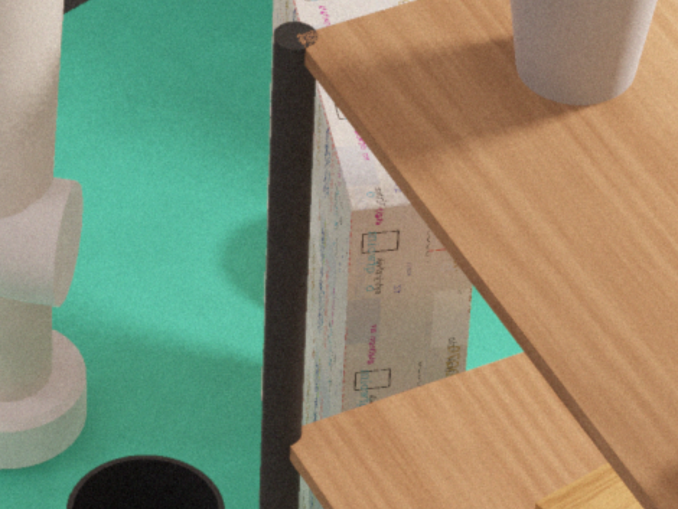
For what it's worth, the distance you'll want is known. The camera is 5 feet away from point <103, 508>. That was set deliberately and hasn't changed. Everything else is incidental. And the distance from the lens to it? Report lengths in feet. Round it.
5
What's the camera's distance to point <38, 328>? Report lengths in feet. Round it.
5
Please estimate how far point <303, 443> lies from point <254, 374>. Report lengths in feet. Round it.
1
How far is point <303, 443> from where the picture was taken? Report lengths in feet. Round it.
5
